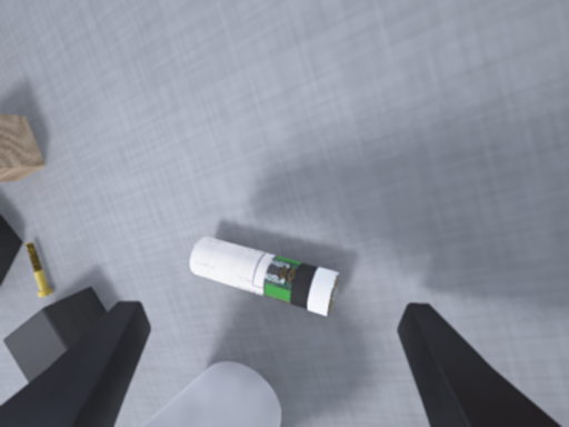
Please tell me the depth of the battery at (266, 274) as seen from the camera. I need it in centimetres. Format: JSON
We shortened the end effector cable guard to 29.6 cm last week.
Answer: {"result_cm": 12.1}
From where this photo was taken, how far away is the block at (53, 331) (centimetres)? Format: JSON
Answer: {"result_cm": 16.1}
